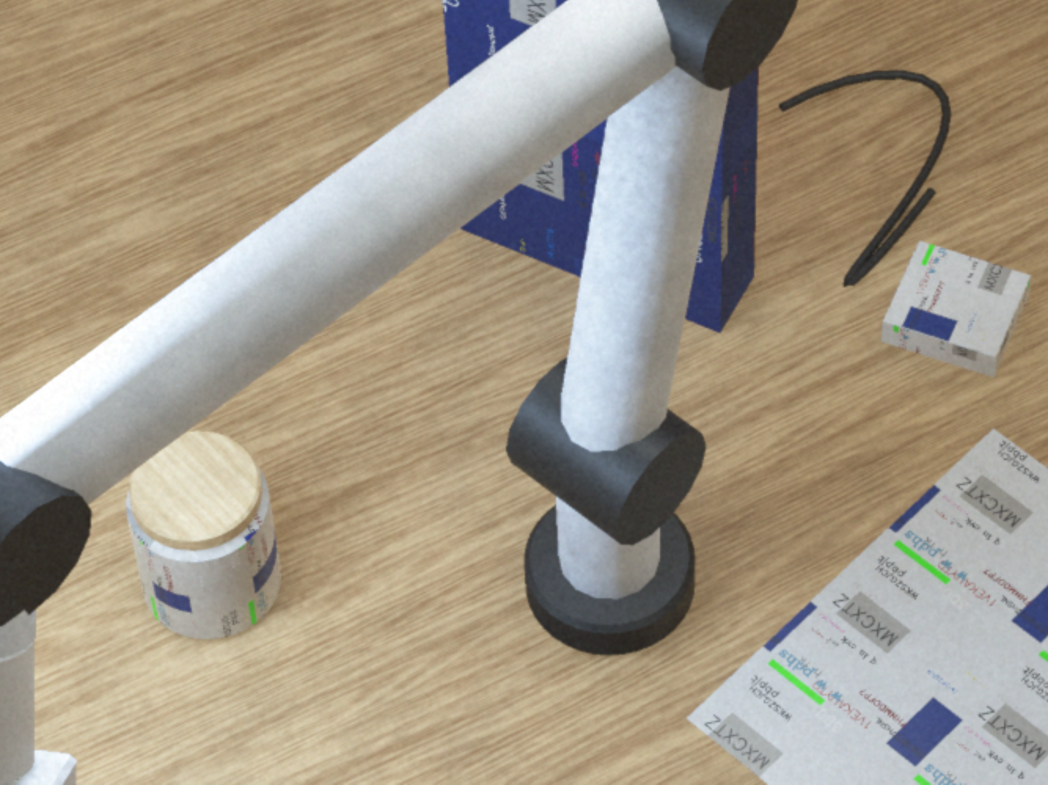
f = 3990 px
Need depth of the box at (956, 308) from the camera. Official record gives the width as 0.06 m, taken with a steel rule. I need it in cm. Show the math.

True size = 6.0 cm (from the question)
Edge pixels: (898, 289), (1014, 327)
Size in the image = √((1014 - 898)² + (327 - 289)²) = 122 px
Depth = focal length × true size / size in the image = 3990 × 6.0 / 122 = 196.2 cm
